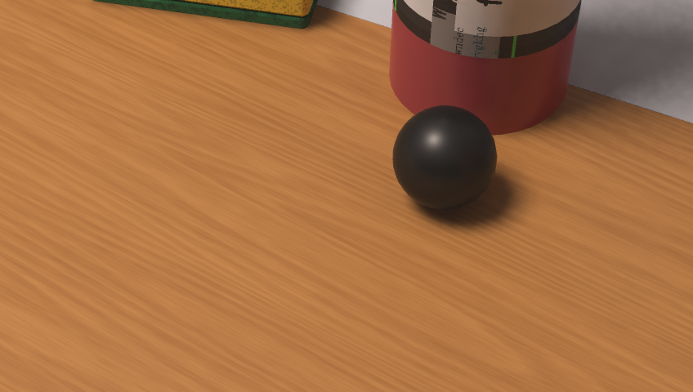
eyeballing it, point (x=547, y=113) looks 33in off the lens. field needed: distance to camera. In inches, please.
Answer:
24.3
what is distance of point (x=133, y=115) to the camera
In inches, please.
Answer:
24.3
